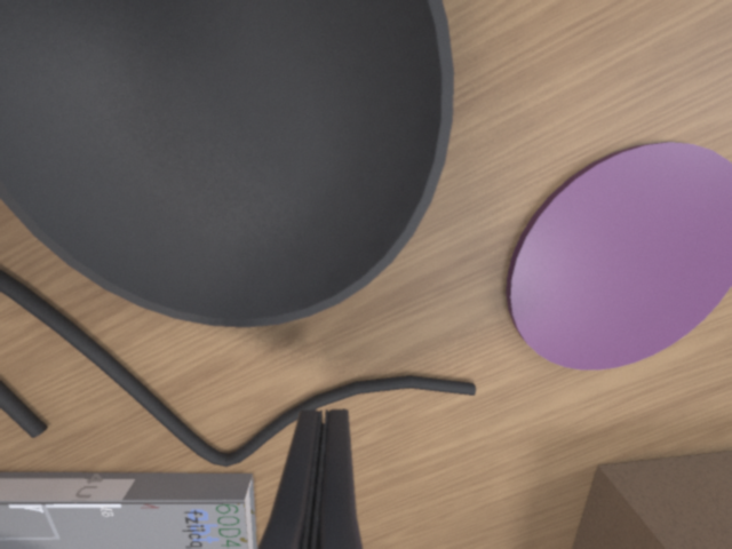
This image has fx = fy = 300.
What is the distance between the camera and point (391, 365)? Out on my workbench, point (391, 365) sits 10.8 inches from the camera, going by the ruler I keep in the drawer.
Seen from the camera, point (391, 365) lies at a depth of 10.8 inches.
